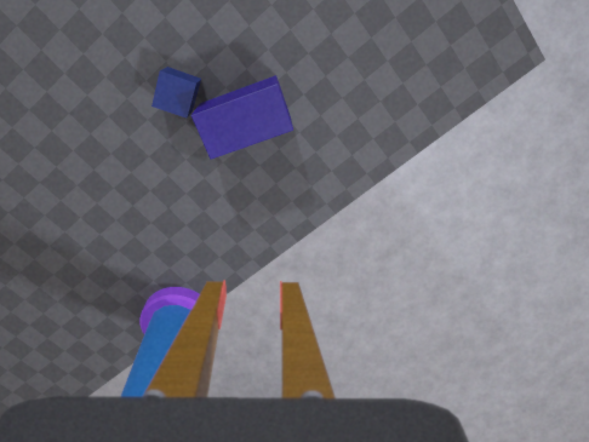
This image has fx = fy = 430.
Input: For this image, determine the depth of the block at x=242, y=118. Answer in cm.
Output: 39.1 cm
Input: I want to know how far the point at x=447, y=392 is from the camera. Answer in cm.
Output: 184.6 cm
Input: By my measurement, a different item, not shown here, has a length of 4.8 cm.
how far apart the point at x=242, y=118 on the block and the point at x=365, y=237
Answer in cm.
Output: 115.8 cm
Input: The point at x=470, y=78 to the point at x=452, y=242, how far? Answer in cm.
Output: 116.5 cm
